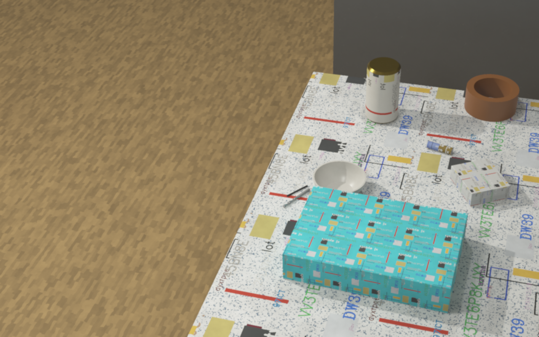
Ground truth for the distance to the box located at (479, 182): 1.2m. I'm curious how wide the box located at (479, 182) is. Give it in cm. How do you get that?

Distance ≈ 120.0 cm, as given
Edges: (456, 186), (503, 177)
Span in the image = √((503 - 456)² + (186 - 177)²) = 48 px
Focal length ≈ 860 px
Physical span = distance × span in the image / focal length = 120.0 × 48 / 860 = 6.7 cm
